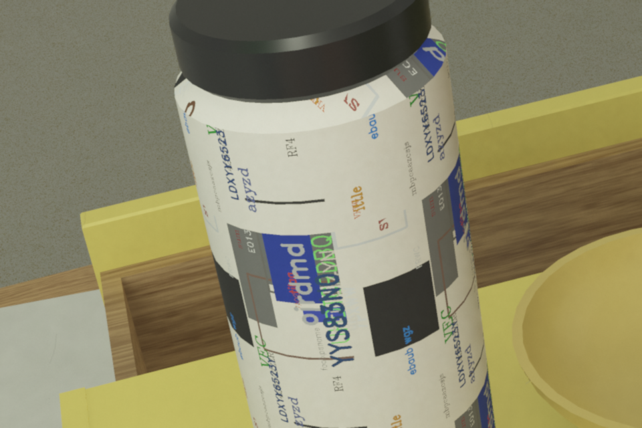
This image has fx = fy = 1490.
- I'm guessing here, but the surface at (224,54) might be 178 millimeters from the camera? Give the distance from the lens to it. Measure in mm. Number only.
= 319
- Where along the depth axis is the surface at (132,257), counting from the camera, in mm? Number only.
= 604
